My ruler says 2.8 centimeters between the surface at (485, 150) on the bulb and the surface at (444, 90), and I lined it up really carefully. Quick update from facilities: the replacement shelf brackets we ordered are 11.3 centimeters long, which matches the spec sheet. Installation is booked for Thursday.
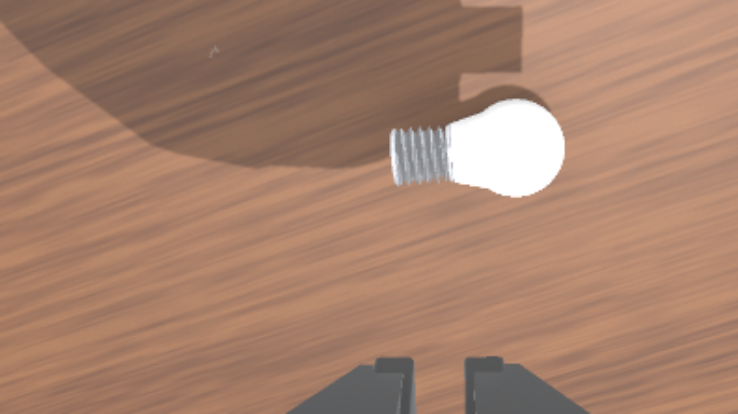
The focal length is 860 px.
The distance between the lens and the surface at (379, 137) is 26.2 centimeters.
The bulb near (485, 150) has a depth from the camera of 23.5 centimeters.
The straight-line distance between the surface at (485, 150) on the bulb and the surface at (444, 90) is 2.8 centimeters.
